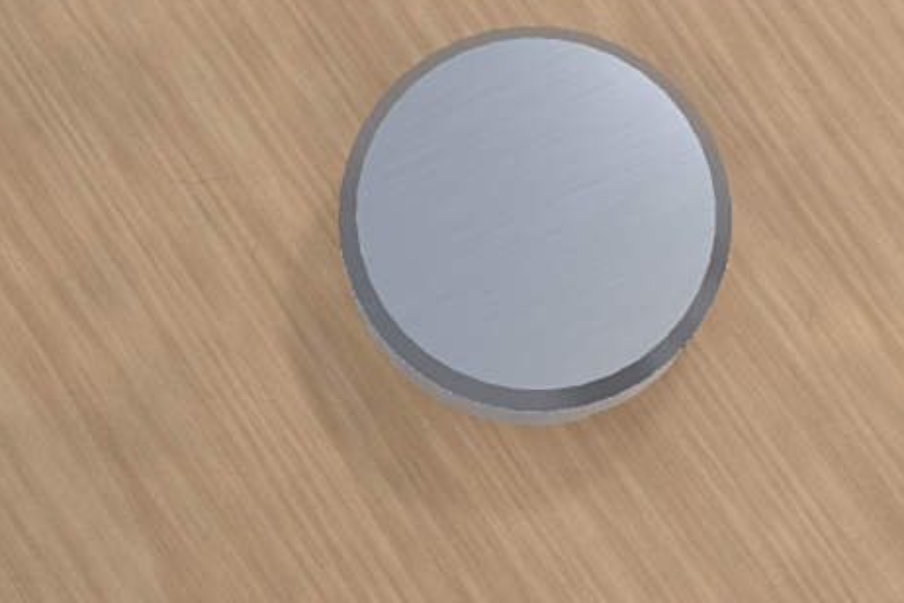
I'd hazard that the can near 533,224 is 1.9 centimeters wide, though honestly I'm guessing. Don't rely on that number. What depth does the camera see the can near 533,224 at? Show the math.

Actual size ≈ 8.4 cm
Opposite edges: (339, 225), (730, 225)
Apparent size = 730 − 339 = 391 px
Focal length ≈ 2090 px
Distance from the camera = focal length × actual size ÷ apparent size = 2090 × 8.4 ÷ 391 = 44.9 cm
